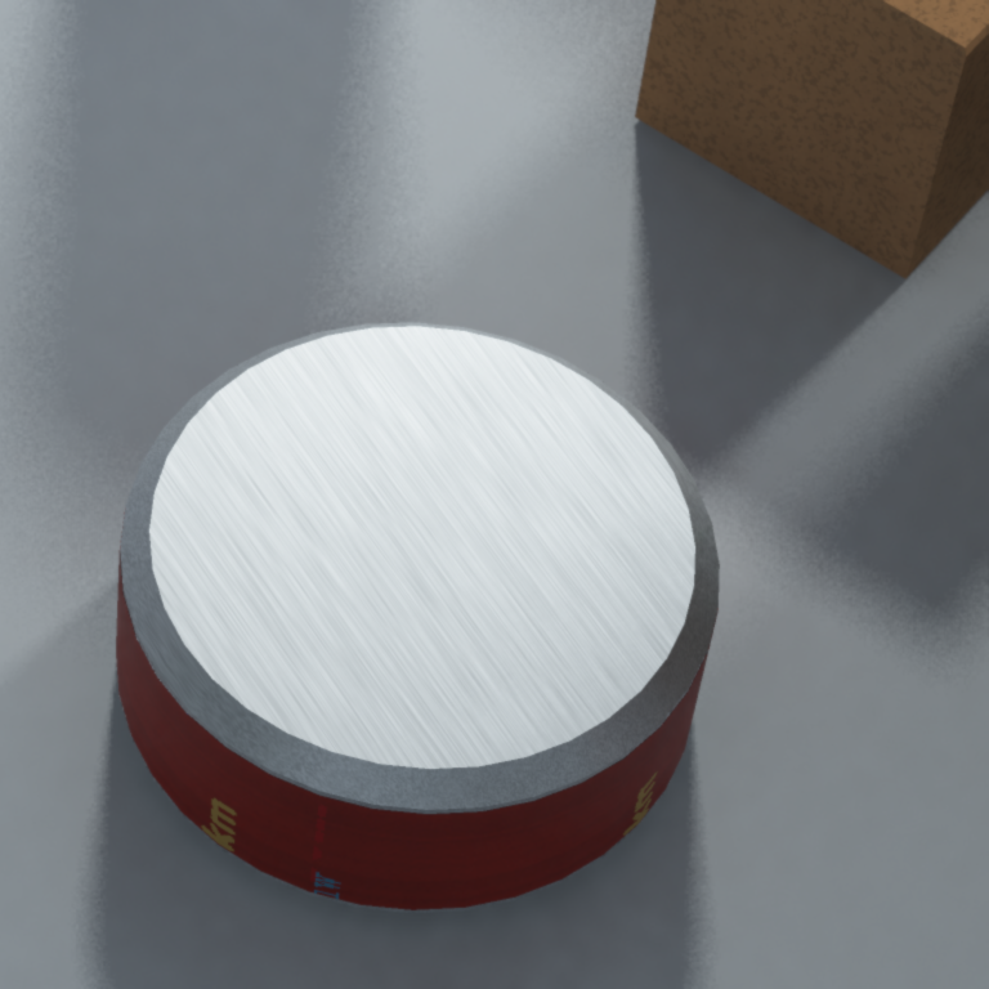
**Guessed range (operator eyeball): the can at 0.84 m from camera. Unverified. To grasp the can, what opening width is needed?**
Approximately 0.083 m.

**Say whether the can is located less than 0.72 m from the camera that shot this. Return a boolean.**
True

